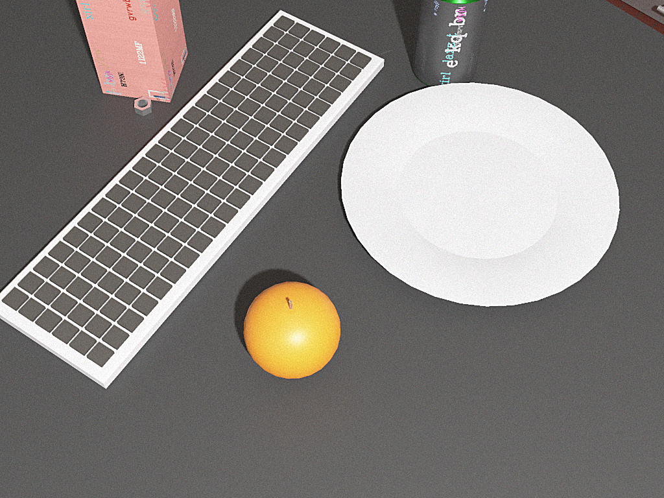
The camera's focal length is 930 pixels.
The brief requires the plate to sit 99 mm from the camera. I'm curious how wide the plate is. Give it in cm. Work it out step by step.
Depth ≈ 85.6 cm
Edge pixels: (342, 194), (618, 194)
Span in the image = 618 − 342 = 276 px
Real span = depth × span in the image / focal length = 85.6 × 276 / 930 = 25.4 cm
